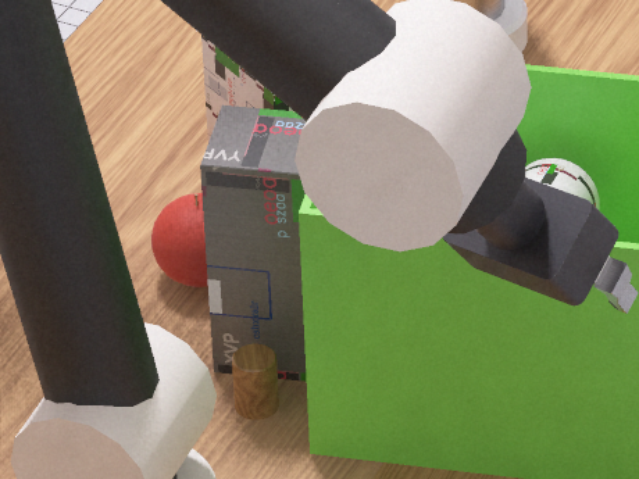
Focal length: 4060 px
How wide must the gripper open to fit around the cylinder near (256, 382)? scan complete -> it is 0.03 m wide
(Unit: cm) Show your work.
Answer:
True size ≈ 3.0 cm (your figure)
No estimate is needed, so the answer is 3.0 cm.
